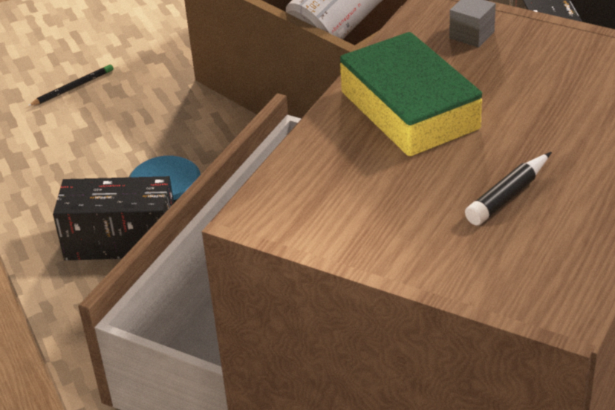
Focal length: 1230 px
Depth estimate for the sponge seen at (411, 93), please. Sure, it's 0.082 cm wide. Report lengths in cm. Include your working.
0.082 cm can't be right, so I'll go by the picture.
True size ~ 8.2 cm
Endpoints: (377, 126), (443, 58)
Apparent size = sqrt((443 - 377)**2 + (126 - 58)**2) = 95 px
Depth = focal length * true size / apparent size = 1230 * 8.2 / 95 = 106.2 cm
